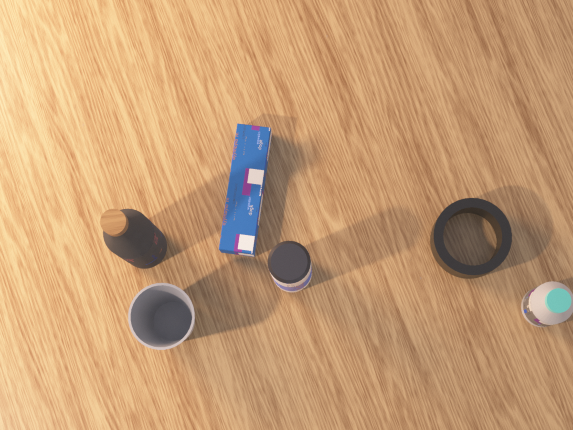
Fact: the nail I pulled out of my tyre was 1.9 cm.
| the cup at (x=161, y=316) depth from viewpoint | 149 cm |
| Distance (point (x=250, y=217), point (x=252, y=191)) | 3 cm |
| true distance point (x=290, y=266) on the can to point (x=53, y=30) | 50 cm |
